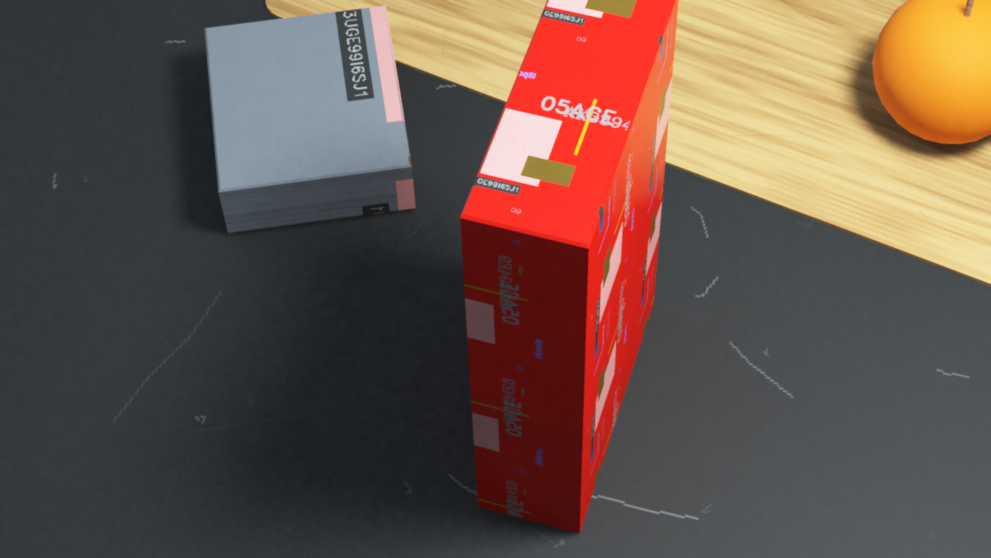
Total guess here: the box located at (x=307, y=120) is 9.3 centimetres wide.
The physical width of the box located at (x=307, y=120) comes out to 7.1 centimetres.
